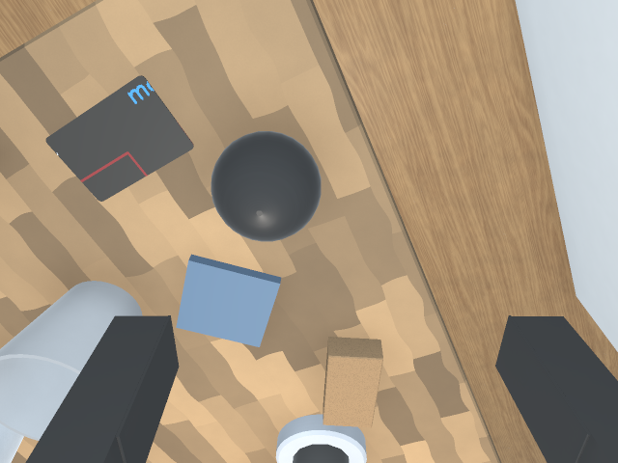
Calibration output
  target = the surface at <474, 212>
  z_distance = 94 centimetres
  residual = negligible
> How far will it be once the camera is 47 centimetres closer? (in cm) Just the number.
47
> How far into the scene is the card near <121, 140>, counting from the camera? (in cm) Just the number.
22.2
